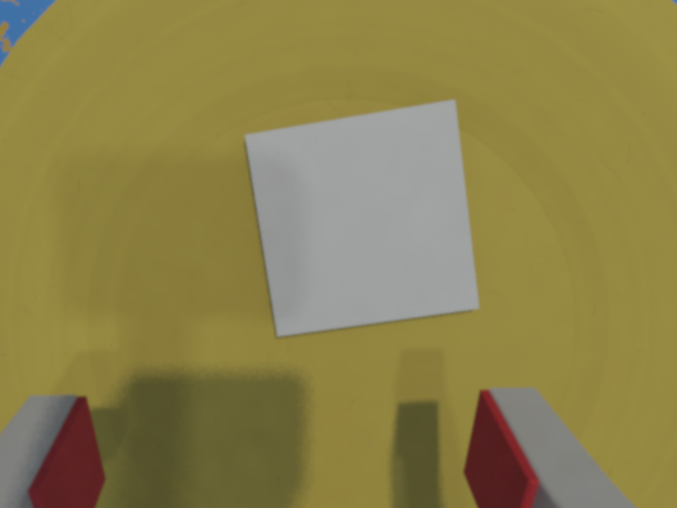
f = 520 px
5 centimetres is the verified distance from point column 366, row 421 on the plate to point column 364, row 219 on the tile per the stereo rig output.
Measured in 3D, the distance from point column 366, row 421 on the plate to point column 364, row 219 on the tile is 5 centimetres.
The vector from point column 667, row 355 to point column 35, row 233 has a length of 15 centimetres.
